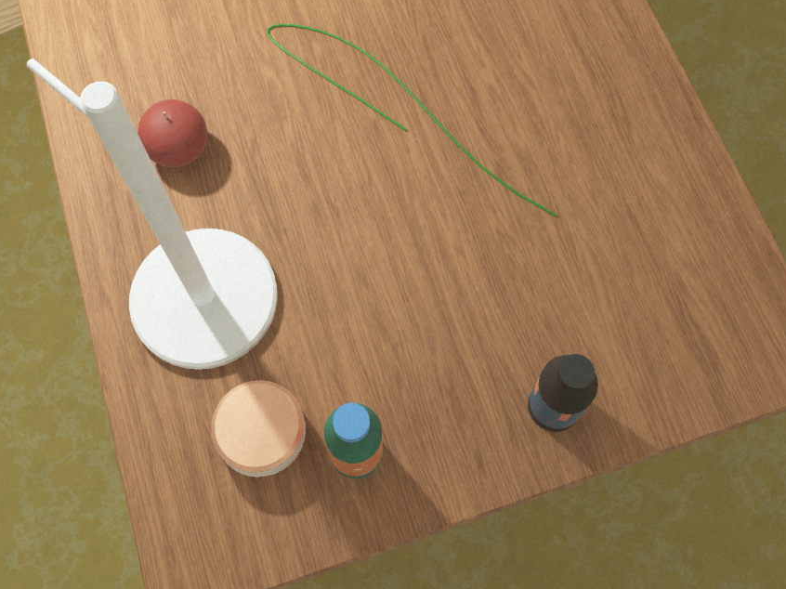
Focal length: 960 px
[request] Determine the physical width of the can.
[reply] 8.4 cm
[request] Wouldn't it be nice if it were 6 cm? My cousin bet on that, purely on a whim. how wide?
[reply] 8.4 cm
